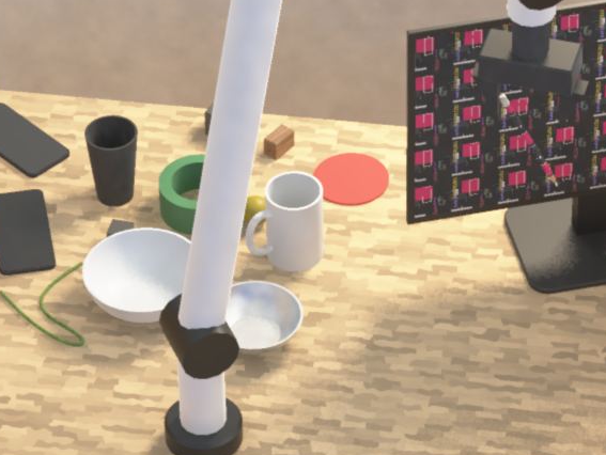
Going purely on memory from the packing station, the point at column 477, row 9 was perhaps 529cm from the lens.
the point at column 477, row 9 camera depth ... 514cm
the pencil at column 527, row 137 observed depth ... 438cm
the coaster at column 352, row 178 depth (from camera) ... 485cm
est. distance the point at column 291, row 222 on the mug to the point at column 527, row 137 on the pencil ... 42cm
